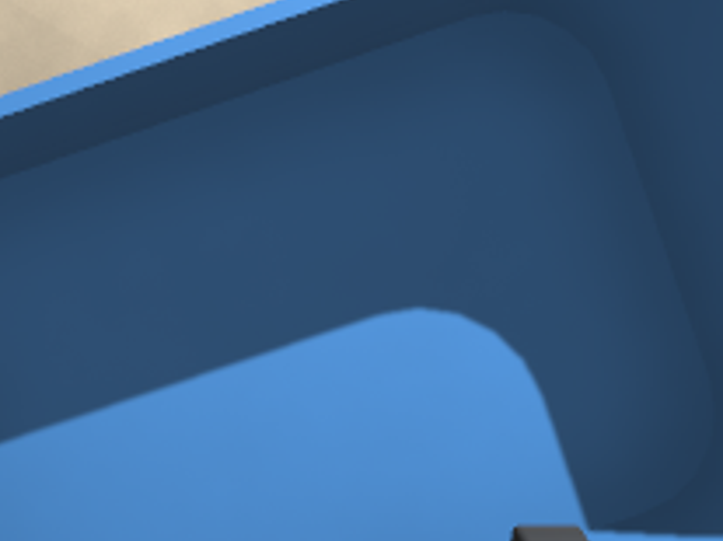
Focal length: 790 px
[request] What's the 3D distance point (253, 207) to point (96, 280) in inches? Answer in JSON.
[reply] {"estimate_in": 2.4}
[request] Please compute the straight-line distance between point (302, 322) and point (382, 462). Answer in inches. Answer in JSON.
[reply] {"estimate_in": 2.3}
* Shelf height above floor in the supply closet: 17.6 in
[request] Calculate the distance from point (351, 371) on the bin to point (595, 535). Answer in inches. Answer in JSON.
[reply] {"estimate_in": 4}
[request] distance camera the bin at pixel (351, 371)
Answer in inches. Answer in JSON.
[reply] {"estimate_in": 11.4}
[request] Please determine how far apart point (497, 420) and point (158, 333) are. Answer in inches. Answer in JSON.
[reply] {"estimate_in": 4.9}
